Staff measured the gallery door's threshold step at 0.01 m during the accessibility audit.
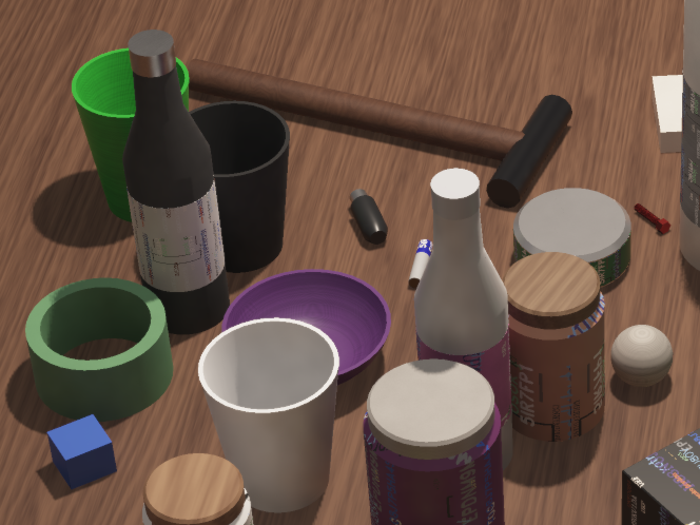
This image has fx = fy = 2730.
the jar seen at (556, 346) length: 0.13 m
